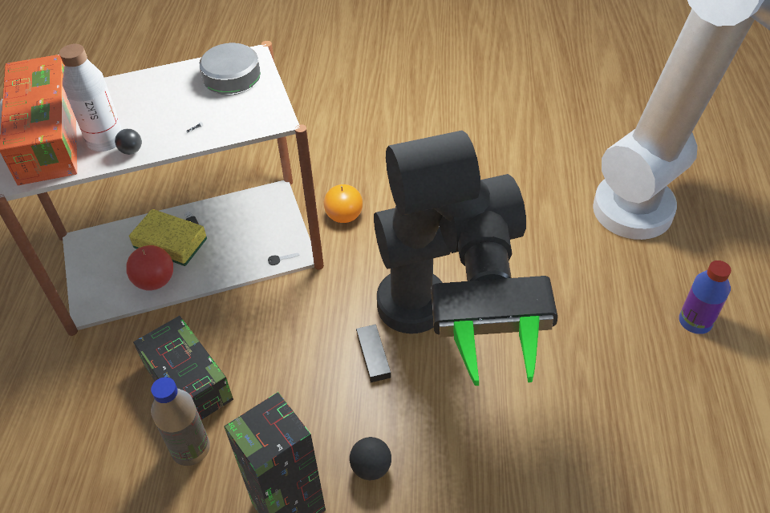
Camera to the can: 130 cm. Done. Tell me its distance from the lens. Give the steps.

Depth = 130.0 cm, as given
No estimate is needed, so the answer is 130.0 cm.
